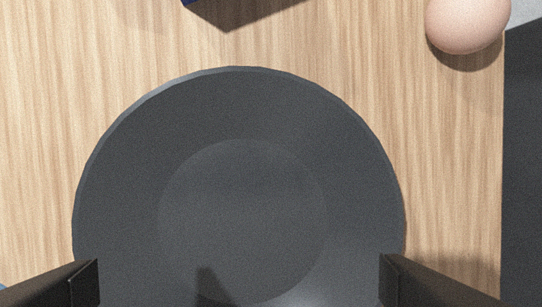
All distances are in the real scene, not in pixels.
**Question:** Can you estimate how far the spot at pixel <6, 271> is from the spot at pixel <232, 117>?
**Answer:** 6.6 in

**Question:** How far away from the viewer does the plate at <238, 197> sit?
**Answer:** 8.2 in

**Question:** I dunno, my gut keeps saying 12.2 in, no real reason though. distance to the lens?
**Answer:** 8.2 in

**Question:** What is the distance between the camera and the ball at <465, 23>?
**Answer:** 6.9 in

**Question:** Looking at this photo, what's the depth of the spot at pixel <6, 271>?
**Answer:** 8 in

